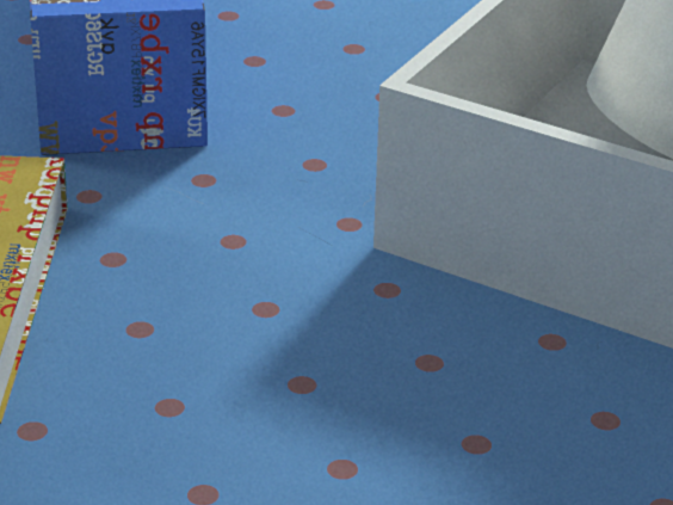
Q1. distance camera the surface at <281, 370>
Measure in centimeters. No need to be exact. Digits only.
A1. 70

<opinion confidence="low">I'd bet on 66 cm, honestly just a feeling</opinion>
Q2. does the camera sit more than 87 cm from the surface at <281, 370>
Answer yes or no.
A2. No

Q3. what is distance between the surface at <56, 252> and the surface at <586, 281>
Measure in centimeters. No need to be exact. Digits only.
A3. 21

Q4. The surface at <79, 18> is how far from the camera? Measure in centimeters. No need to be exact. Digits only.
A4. 79

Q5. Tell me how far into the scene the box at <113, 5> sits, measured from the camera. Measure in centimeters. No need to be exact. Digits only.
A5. 80

